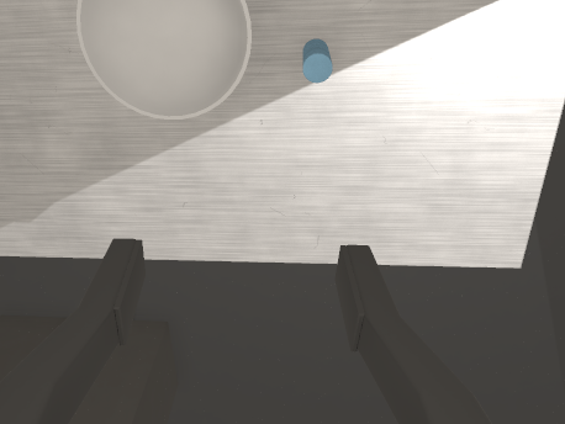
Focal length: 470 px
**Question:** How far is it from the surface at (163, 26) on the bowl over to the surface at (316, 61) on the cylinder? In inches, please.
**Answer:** roughly 5.2 in

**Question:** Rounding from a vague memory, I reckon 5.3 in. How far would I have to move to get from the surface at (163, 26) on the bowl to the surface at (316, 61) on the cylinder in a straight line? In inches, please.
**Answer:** That's roughly 5.2 in.

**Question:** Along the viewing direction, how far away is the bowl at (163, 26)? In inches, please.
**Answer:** That's 14.3 in.

